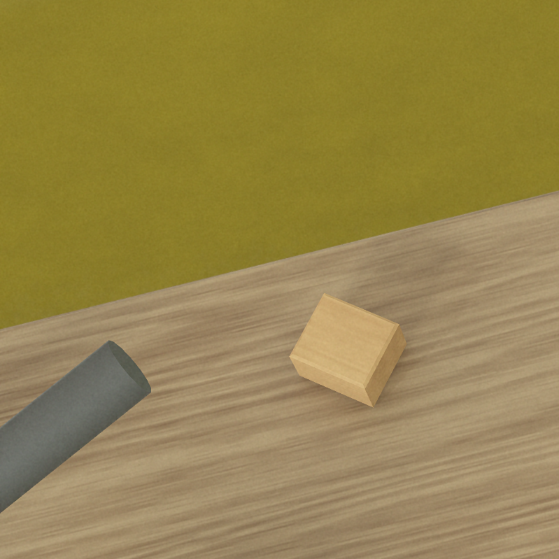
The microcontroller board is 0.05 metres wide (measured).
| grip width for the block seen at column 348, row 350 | 0.03 metres |
